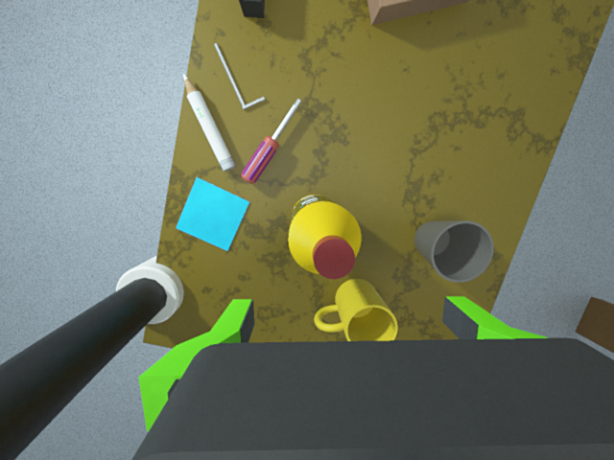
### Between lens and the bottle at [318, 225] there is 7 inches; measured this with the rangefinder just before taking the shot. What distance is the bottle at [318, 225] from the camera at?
The camera is 7 inches from the bottle at [318, 225].

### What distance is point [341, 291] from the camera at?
Depth: 13 inches.

